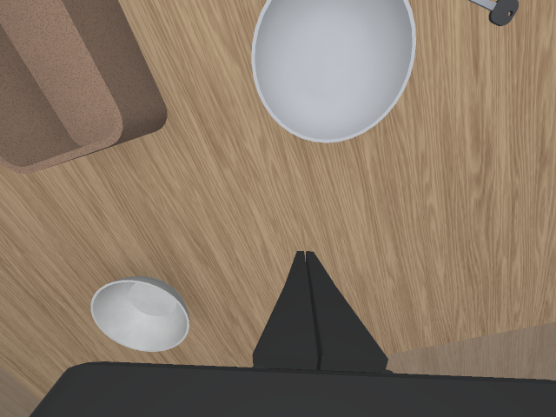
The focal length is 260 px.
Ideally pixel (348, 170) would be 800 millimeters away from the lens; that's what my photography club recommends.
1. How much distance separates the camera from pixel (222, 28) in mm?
236 millimeters
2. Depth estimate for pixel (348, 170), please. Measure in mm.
288 millimeters
